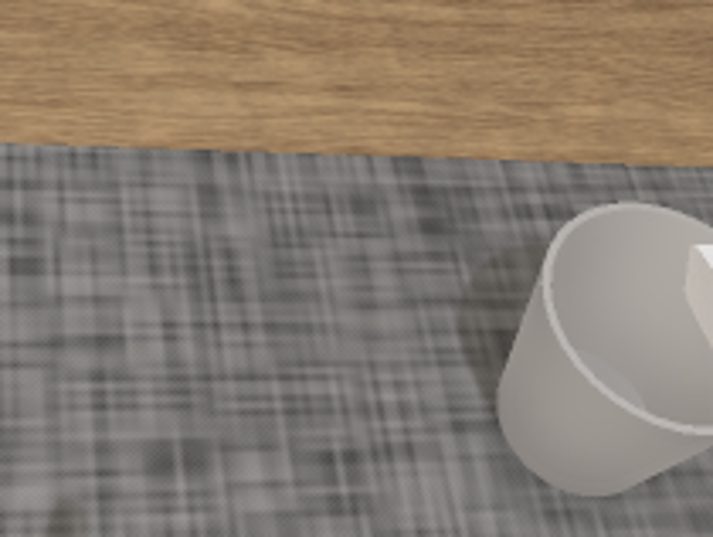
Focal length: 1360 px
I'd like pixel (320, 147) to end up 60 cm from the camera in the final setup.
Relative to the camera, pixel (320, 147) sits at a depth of 154 cm.
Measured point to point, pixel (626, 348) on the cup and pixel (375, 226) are 11.1 cm apart.
